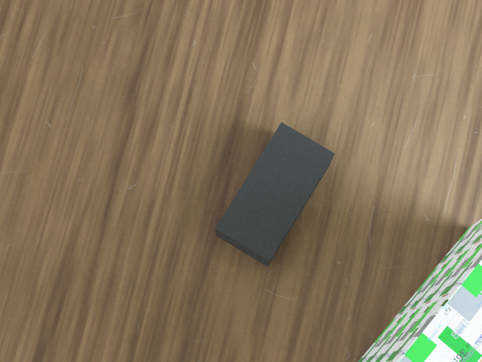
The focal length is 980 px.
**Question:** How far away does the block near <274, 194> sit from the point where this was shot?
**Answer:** approx. 75.8 centimetres

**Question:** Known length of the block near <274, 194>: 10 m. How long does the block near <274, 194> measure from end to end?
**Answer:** Roughly 10.2 centimetres. The 10 m figure must have the wrong number or unit.

